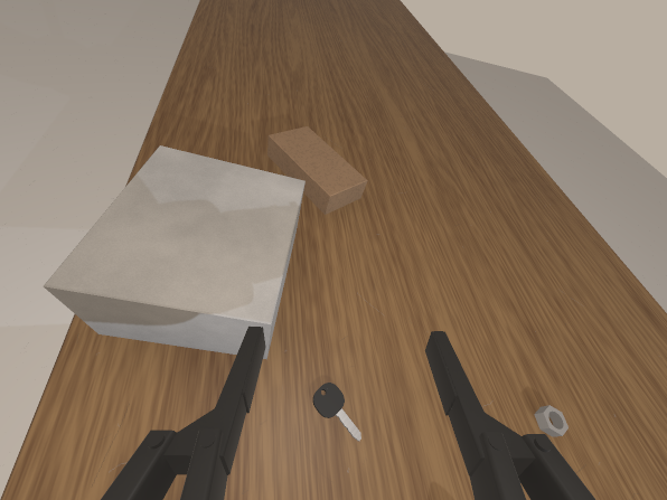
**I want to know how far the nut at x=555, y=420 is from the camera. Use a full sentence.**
Along the camera's viewing axis, the nut at x=555, y=420 is 233 millimeters out.

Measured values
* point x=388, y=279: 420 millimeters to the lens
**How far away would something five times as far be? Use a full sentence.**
Going by the figure you gave, it's 2100 millimeters.

